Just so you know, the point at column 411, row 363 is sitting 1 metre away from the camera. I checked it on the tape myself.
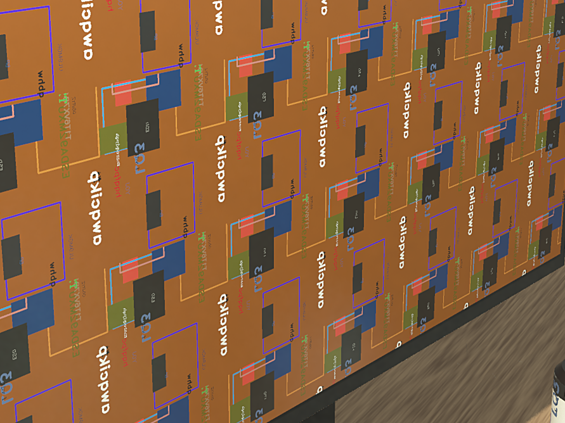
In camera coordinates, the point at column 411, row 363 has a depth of 1 metre.
